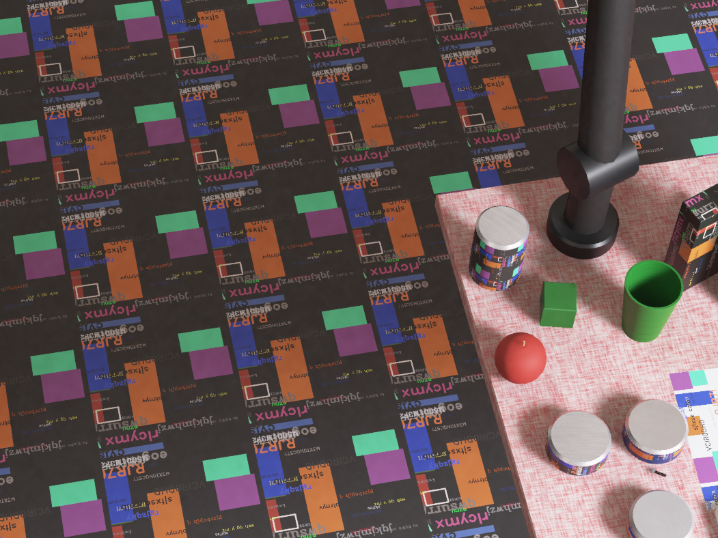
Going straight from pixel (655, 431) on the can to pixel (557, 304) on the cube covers 0.7 ft.
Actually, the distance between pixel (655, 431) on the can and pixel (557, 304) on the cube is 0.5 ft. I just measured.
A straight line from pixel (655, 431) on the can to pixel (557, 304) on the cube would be 0.5 ft long.
